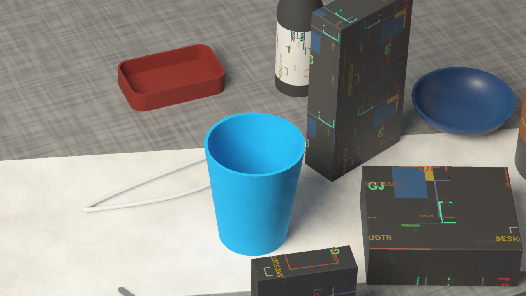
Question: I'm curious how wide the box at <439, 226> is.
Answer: 14 centimetres

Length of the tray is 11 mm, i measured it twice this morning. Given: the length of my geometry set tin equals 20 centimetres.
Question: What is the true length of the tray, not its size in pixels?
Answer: It looks closer to 11 centimetres, so I'd double-check that 11 mm.

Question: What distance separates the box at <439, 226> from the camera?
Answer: 148 centimetres

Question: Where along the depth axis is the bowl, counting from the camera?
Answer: 169 centimetres

